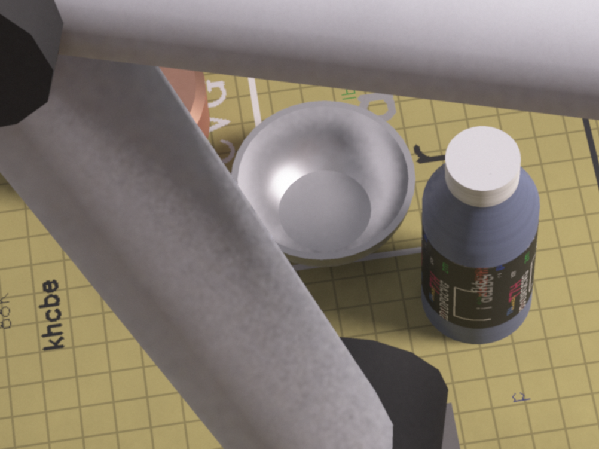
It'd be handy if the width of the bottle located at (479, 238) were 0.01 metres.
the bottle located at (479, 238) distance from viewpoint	1.02 metres
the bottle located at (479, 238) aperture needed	0.05 metres
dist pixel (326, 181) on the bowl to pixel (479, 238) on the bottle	0.13 metres
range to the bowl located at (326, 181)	1.13 metres
